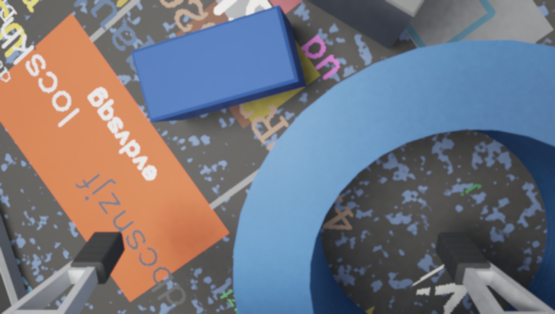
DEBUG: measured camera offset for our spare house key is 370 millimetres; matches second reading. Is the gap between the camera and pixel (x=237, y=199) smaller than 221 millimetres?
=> Yes.
